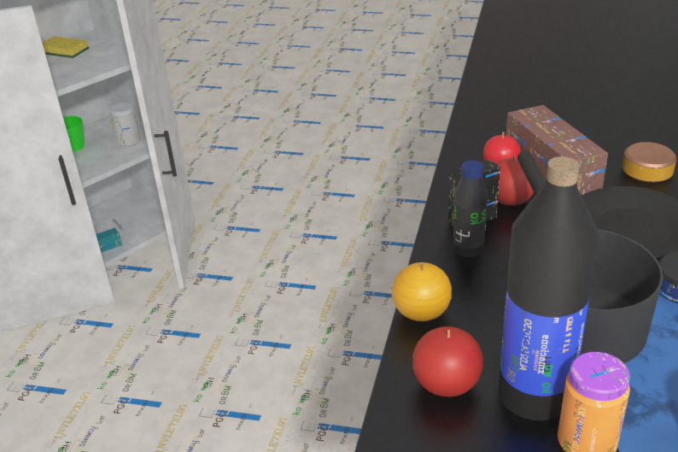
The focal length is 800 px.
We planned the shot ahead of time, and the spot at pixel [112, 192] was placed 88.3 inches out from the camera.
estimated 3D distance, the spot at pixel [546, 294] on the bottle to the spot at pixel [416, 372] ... 6.6 inches
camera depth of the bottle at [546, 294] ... 26 inches
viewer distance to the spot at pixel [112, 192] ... 88.3 inches
